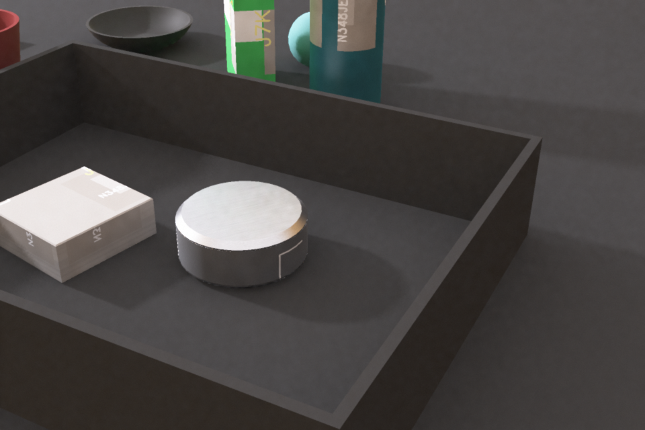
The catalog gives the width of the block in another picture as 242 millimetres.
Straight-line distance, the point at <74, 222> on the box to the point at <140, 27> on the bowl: 472 millimetres.
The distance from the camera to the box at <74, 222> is 539 millimetres.
